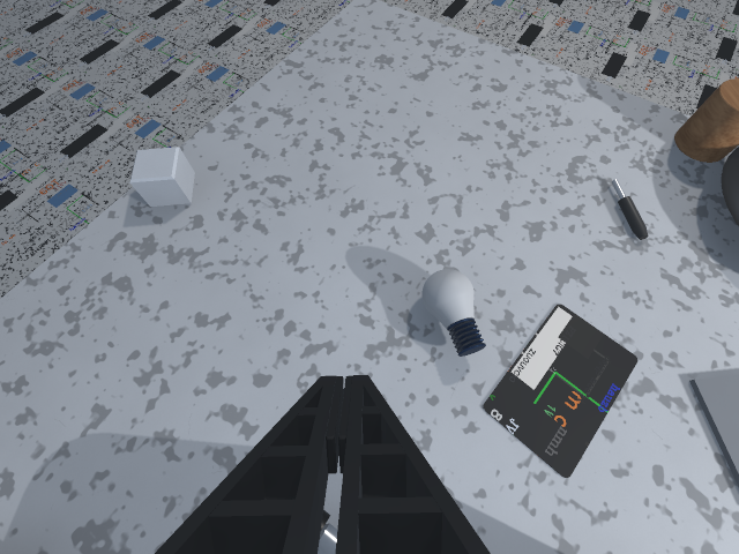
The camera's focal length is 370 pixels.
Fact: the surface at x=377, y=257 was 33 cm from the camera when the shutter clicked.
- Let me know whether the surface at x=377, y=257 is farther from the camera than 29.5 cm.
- yep
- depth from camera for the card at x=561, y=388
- 28 cm
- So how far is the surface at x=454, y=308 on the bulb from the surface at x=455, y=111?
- 25.1 cm
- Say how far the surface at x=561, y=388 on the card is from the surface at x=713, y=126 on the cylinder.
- 29.8 cm
